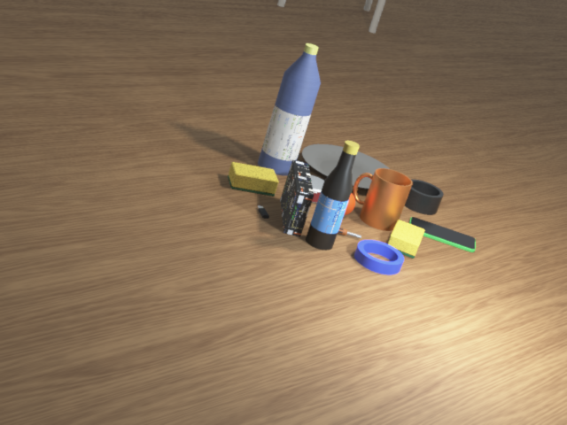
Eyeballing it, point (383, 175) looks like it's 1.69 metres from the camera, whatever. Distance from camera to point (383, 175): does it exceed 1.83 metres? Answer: Yes
